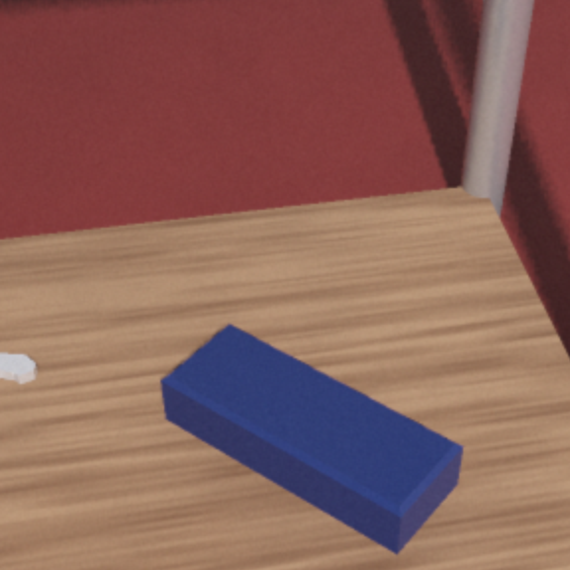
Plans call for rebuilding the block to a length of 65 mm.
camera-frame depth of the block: 228 mm
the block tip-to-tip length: 62 mm
